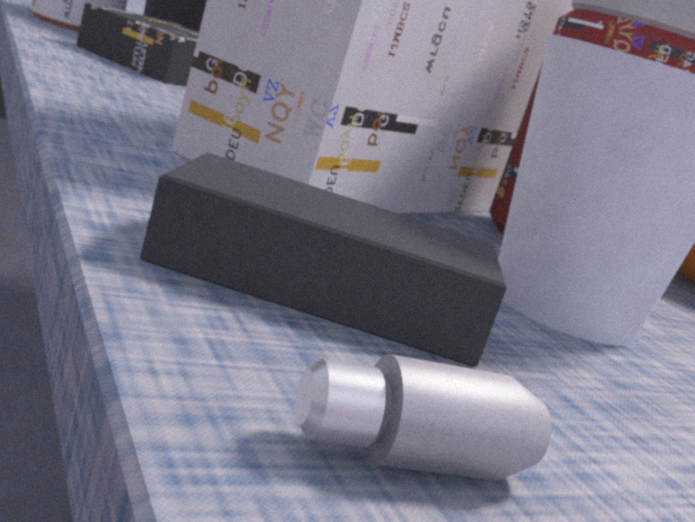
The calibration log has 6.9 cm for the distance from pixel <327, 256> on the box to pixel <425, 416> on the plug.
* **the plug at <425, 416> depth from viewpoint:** 13.3 cm
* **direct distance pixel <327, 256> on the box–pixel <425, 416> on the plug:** 6.9 cm
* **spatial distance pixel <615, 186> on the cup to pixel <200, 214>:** 11.7 cm
